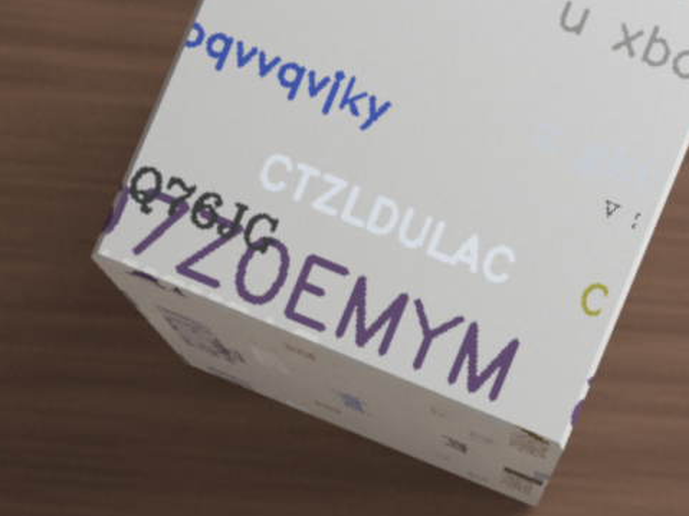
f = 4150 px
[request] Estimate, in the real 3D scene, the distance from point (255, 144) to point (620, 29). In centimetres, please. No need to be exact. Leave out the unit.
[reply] 5
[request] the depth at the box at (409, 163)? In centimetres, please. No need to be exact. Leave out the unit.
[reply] 59
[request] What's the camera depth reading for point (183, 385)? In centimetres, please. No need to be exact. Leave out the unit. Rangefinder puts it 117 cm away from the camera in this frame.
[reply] 117
